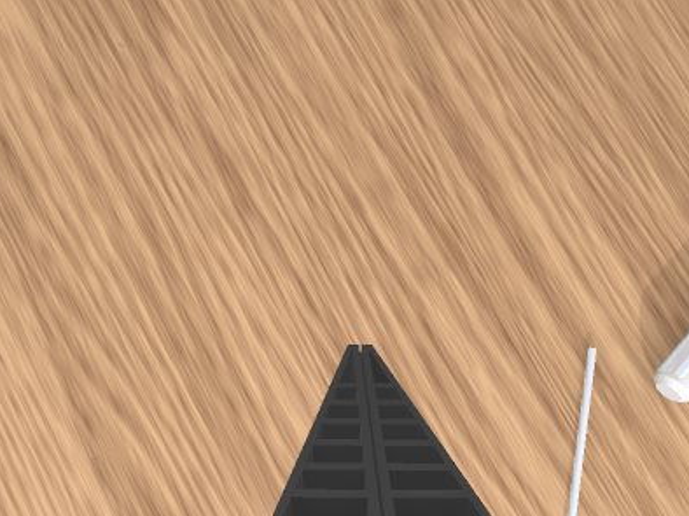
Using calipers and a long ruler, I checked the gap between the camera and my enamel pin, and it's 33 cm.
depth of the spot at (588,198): 29.7 cm
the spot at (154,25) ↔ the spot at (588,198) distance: 24.3 cm
